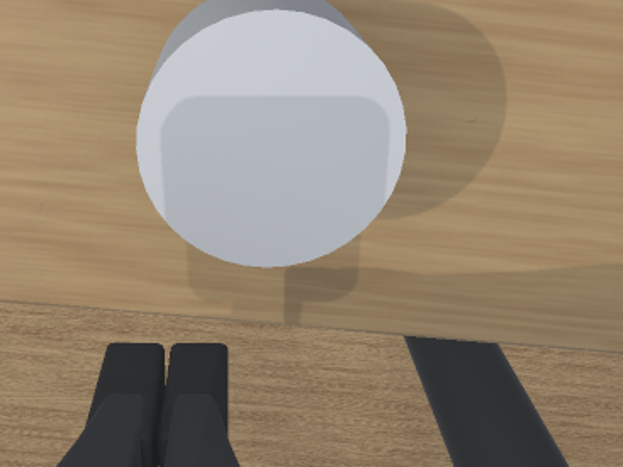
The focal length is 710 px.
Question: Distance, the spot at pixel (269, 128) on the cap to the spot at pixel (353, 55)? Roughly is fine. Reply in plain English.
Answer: Taking depth into account, the spot at pixel (269, 128) on the cap and the spot at pixel (353, 55) are 2 cm apart.

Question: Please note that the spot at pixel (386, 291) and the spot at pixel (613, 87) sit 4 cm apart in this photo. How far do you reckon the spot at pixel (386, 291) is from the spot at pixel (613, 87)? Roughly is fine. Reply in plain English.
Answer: A straight line from the spot at pixel (386, 291) to the spot at pixel (613, 87) would be 4 cm long.

